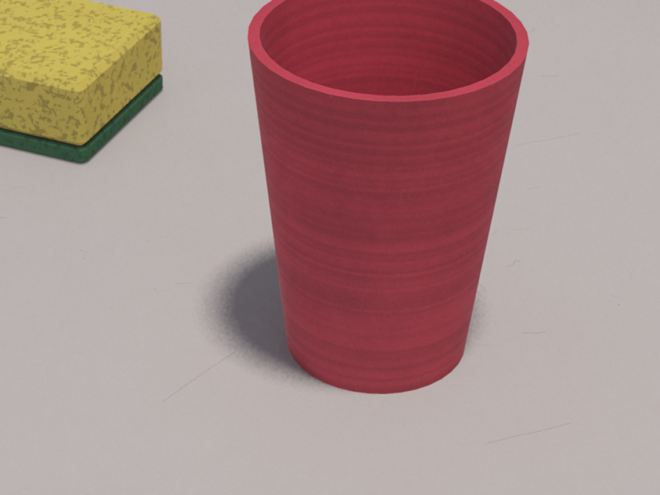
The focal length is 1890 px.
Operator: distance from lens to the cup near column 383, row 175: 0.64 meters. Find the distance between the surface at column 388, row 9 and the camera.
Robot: about 0.705 meters
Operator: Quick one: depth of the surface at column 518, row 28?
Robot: about 0.669 meters
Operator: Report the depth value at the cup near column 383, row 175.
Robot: 0.64 meters
